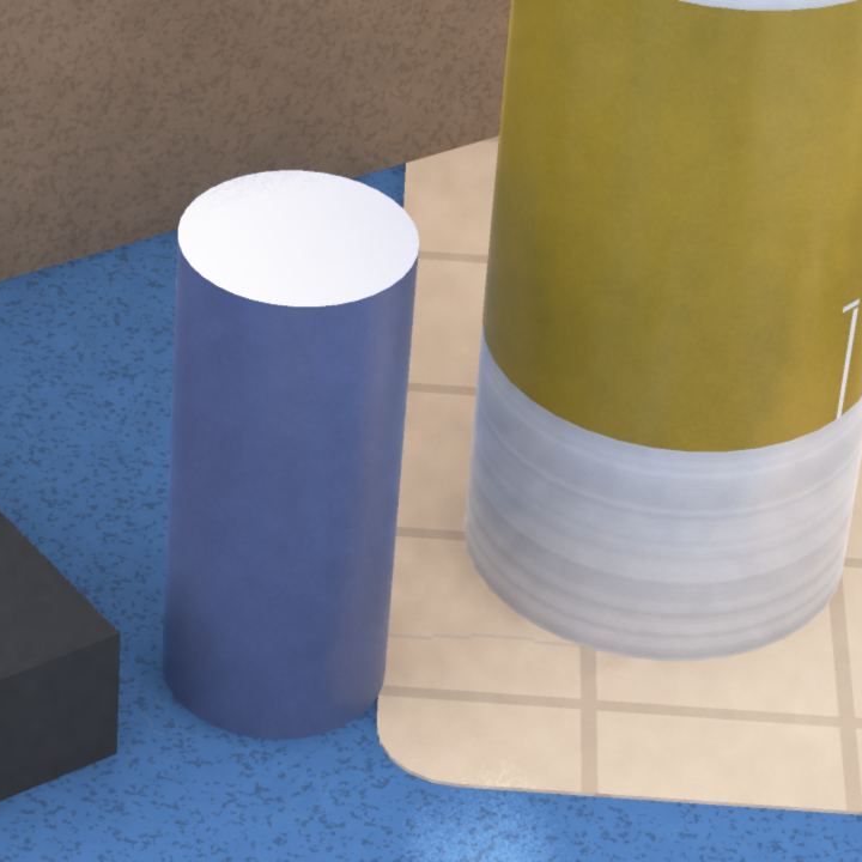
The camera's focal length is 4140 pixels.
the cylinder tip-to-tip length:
8 cm
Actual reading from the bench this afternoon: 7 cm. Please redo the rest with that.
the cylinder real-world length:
7 cm
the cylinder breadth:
3 cm
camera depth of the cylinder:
48 cm
